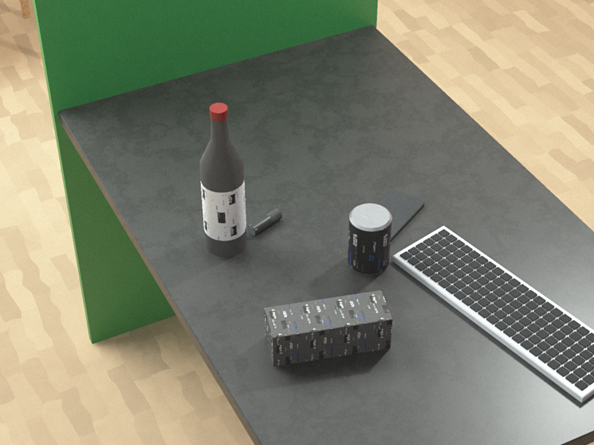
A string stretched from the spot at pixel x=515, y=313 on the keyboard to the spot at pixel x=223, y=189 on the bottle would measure 0.54 m.
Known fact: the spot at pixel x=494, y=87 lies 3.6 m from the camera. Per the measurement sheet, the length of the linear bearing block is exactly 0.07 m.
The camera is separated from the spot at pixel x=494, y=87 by 3.6 m.
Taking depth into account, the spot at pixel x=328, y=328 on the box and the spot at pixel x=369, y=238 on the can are 0.2 m apart.
